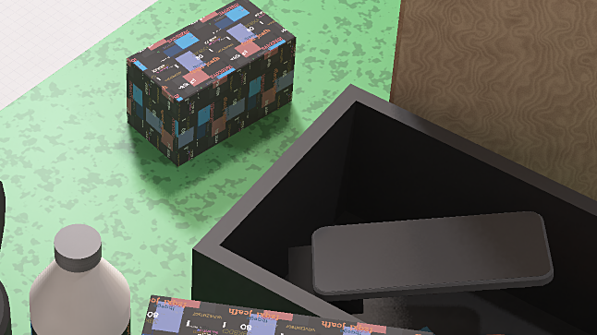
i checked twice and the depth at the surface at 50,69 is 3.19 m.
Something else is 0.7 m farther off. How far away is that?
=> 3.89 m
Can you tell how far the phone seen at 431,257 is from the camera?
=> about 1.59 m
